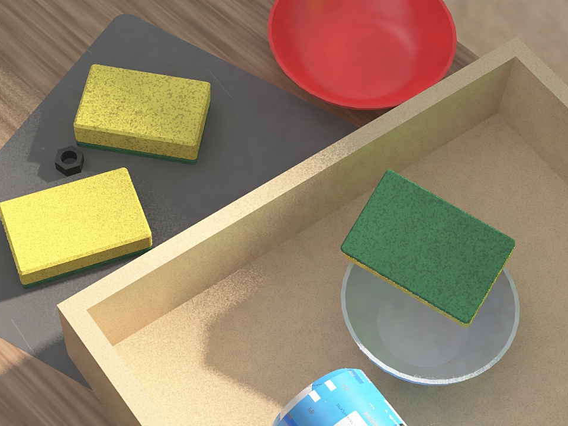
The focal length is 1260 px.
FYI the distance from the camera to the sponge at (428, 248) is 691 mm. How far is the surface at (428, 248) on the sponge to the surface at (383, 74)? It comes to 186 mm.
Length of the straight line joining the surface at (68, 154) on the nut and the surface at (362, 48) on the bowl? It comes to 210 mm.
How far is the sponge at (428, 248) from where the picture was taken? It's 691 mm, as stated.
